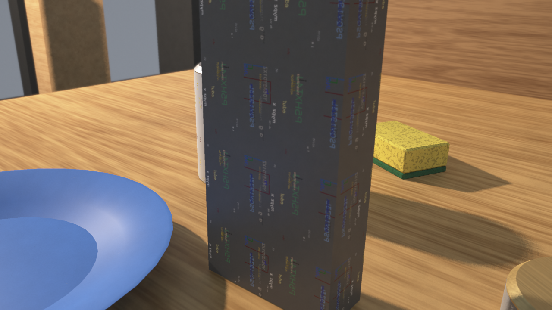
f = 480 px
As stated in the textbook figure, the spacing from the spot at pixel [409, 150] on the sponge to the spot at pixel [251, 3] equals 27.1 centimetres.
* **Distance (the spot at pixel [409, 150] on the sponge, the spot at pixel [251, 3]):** 27.1 centimetres
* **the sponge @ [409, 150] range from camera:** 45.7 centimetres
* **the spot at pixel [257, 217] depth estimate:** 27.3 centimetres
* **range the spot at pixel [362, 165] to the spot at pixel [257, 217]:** 6.8 centimetres
